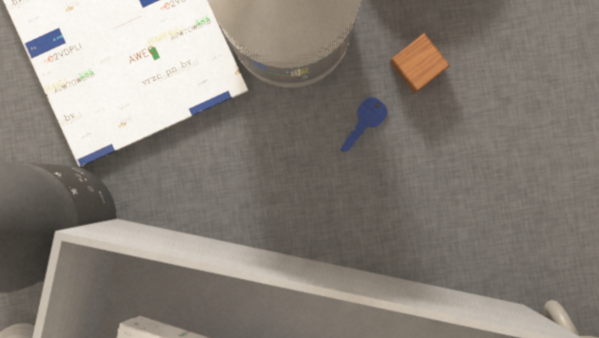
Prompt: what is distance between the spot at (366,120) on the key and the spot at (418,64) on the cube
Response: 2.3 inches

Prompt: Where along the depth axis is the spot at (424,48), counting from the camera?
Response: 34.2 inches

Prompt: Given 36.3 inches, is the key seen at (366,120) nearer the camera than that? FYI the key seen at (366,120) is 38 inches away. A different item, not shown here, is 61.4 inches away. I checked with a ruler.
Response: No

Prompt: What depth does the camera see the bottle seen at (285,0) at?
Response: 26.5 inches

